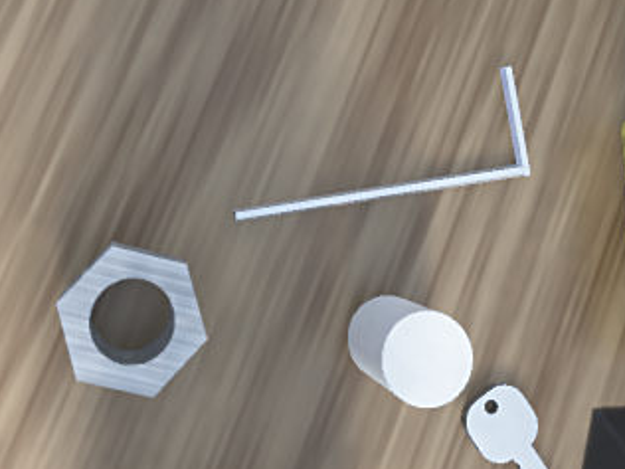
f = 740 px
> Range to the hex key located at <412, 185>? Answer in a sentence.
The hex key located at <412, 185> sits 20.8 cm from the camera.
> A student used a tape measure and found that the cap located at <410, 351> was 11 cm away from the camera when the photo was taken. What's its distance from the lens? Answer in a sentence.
Along the camera's viewing axis, the cap located at <410, 351> is 11 cm out.
